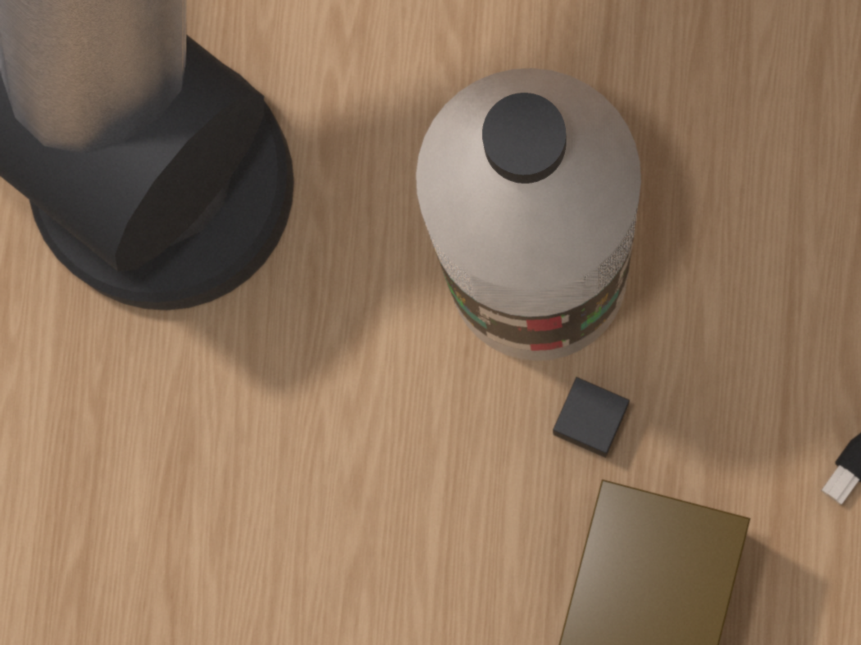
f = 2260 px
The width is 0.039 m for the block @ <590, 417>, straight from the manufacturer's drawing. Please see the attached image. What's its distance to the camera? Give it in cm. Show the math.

Physical span = 3.9 cm (given)
Opposite edges: (563, 405), (617, 428)
Apparent span = sqrt((617 - 563)**2 + (428 - 405)**2) = 59 px
Depth = focal length * physical span / apparent span = 2260 * 3.9 / 59 = 149.4 cm
